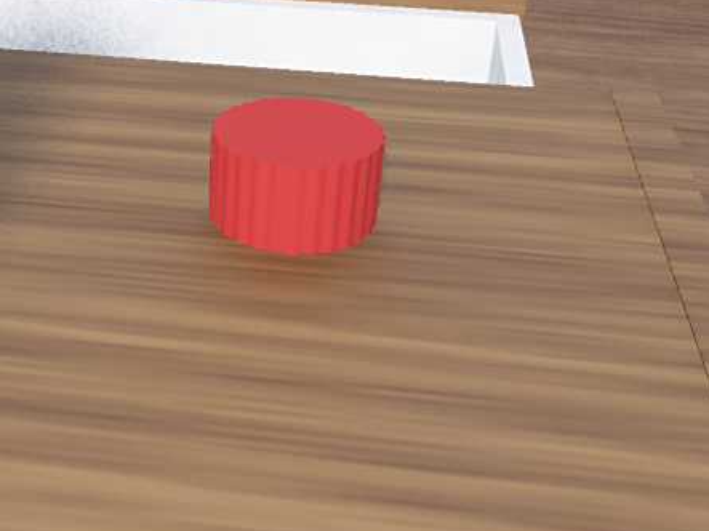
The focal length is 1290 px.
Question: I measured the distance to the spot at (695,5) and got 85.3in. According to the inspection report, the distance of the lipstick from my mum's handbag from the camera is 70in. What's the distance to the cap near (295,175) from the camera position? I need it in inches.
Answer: That's 11.1in.

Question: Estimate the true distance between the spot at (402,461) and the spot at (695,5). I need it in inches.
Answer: Straight line: 81in.

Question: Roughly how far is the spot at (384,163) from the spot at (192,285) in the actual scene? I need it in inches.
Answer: Straight line: 3.2in.

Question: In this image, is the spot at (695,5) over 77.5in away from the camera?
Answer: yes

